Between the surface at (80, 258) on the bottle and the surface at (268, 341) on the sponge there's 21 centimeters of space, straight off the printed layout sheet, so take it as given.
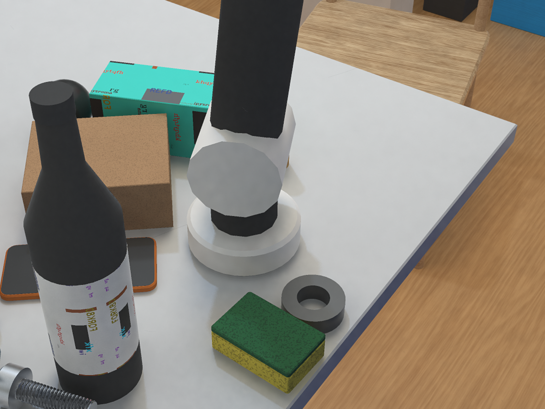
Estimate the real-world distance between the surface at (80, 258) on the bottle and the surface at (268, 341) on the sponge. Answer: 21 centimeters
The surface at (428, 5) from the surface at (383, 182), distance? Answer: 227.8 centimeters
